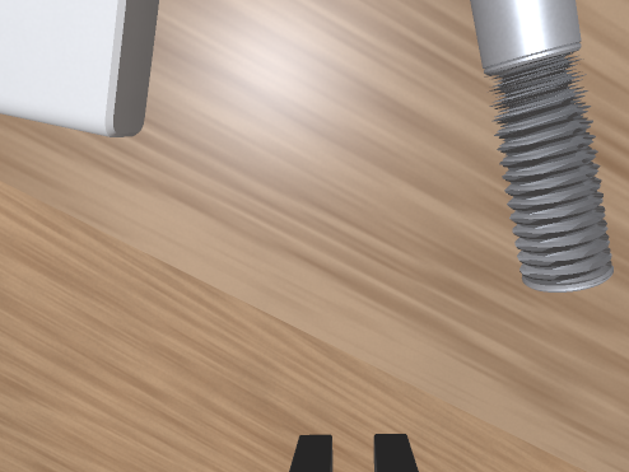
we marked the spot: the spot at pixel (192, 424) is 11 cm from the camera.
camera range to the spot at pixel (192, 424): 11 cm
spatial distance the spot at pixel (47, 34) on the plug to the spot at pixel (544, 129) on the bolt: 7.7 cm
